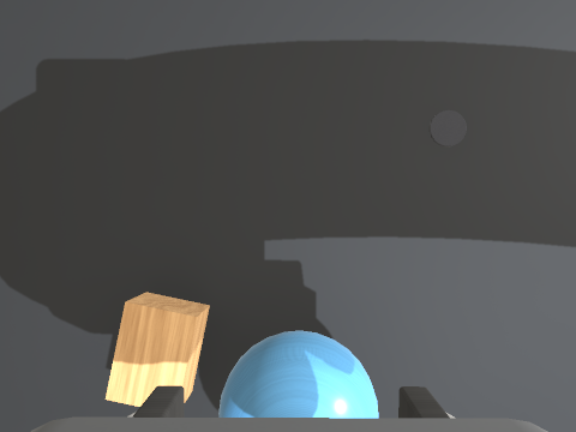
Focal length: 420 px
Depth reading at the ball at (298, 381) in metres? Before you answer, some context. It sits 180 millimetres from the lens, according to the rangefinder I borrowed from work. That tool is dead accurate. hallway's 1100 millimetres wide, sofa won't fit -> 0.18 metres
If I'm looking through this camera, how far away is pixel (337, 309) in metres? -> 0.247 metres
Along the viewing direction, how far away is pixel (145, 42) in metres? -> 0.252 metres
